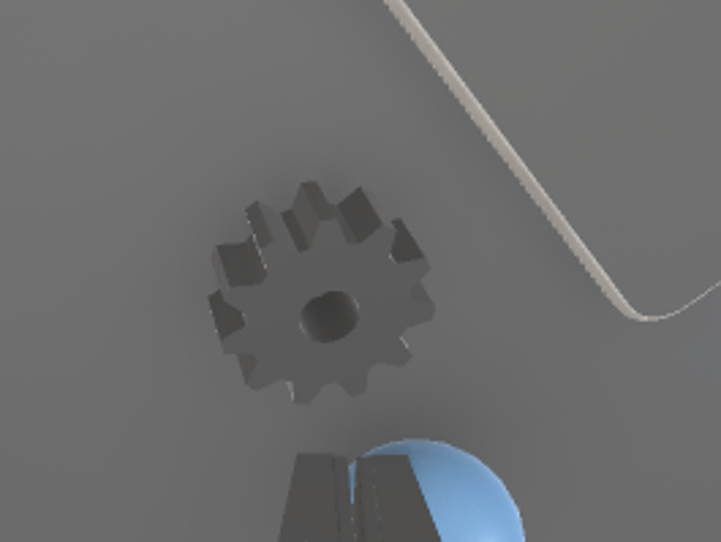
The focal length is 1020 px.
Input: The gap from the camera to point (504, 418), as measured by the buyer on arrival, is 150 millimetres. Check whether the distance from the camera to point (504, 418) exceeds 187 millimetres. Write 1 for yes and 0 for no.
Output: 0
